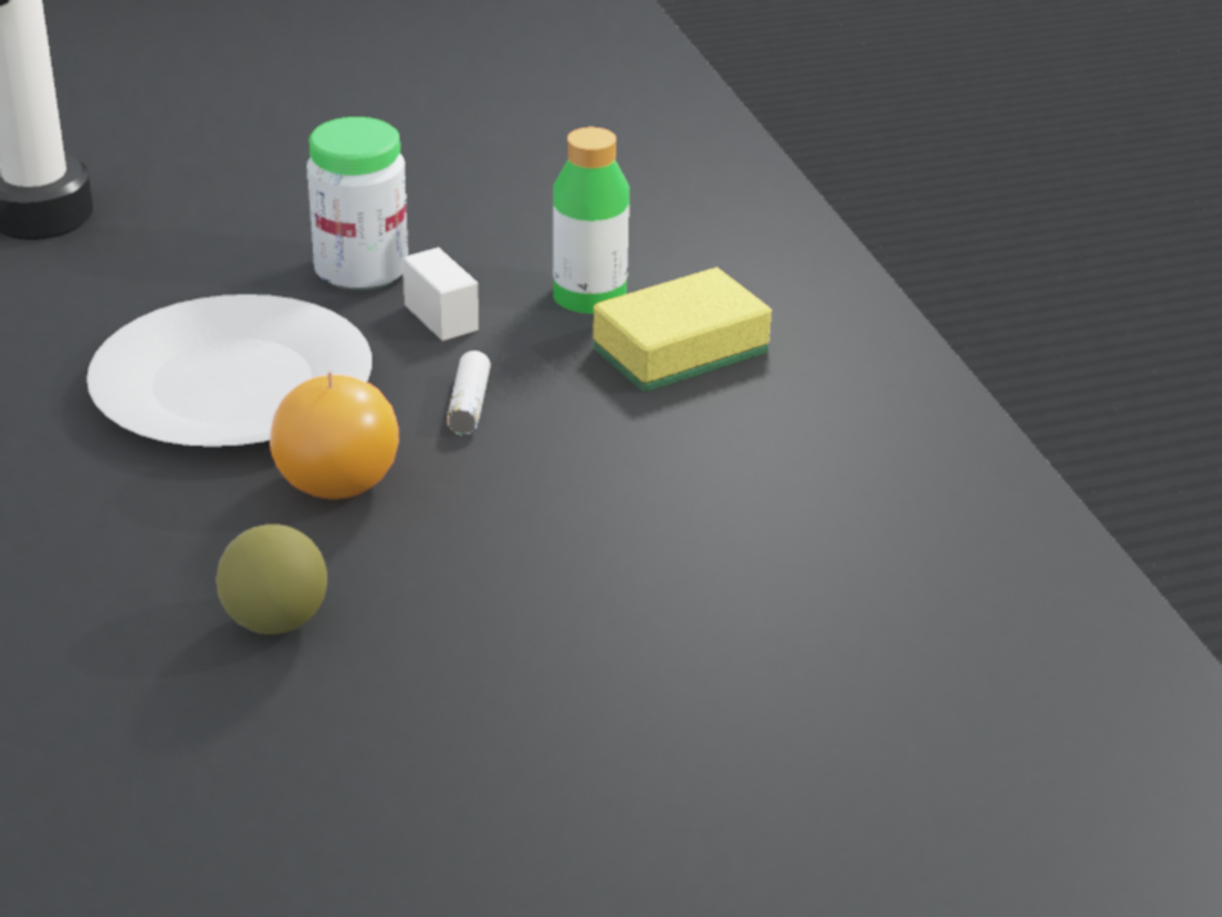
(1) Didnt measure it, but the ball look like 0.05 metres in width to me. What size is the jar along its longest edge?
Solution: 0.11 metres
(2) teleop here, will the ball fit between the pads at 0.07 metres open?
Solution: Yes
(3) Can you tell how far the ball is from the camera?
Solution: 1.06 metres
